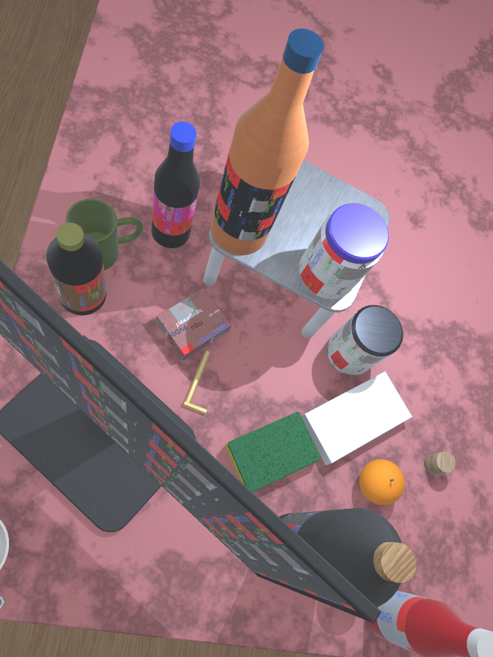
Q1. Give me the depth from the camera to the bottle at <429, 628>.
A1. ~575 millimeters

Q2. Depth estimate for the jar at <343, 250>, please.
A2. ~604 millimeters

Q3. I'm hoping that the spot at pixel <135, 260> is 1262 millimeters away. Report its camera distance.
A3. ~821 millimeters

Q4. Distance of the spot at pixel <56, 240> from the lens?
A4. ~657 millimeters

